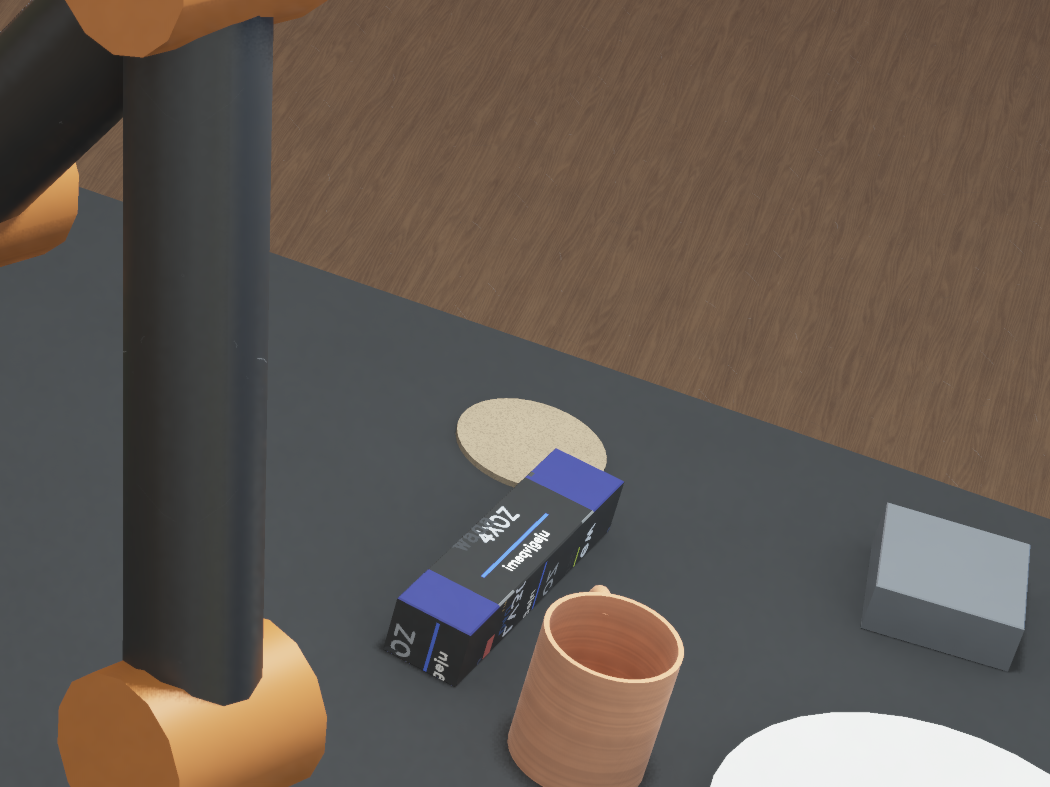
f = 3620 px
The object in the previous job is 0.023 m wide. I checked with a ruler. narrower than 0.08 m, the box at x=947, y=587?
no

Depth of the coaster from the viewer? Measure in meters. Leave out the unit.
2.22

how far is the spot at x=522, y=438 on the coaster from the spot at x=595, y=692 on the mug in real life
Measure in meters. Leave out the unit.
0.34

